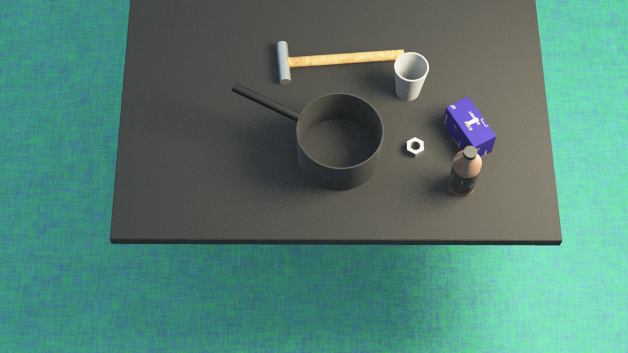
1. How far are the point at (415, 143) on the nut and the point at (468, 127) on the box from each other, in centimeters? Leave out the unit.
14
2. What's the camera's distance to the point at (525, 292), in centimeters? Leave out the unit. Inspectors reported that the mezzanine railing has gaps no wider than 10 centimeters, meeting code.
323
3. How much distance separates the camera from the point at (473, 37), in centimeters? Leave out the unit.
289
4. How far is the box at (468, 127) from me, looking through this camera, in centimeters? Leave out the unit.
268
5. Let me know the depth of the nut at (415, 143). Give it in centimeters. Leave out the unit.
274
